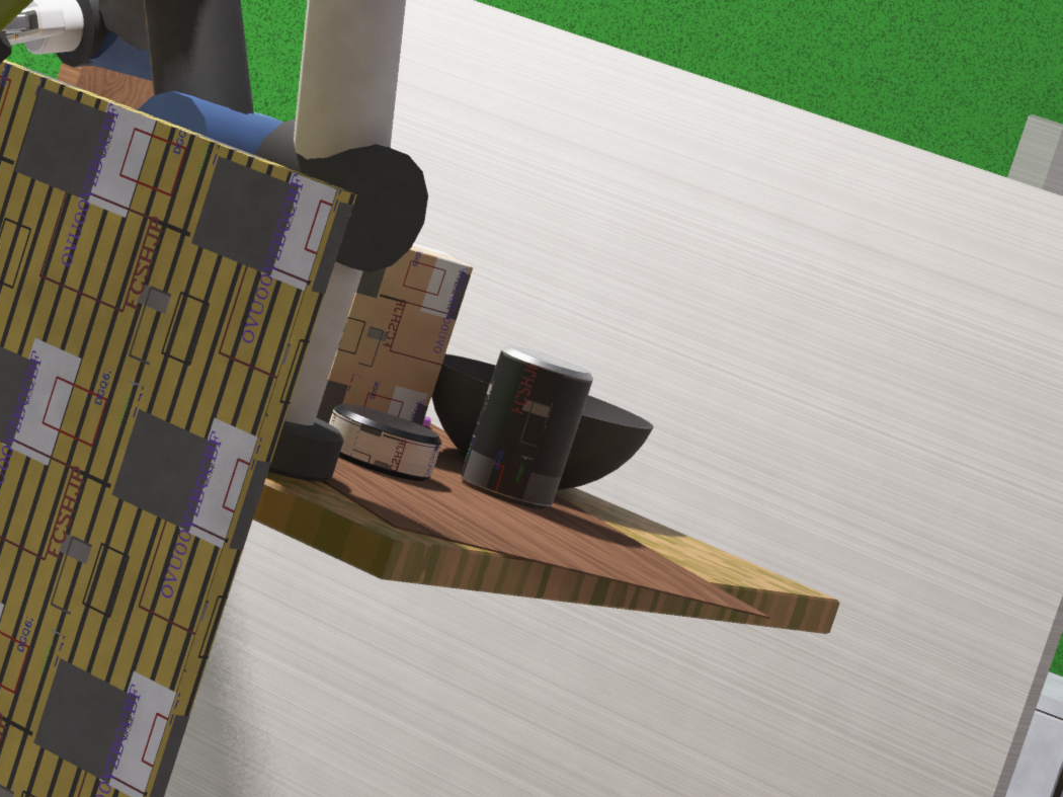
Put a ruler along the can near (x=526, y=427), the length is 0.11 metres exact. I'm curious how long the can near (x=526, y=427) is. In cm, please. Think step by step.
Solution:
Actual size ~ 11.0 cm (as stated)
So the length is 11.0 cm.
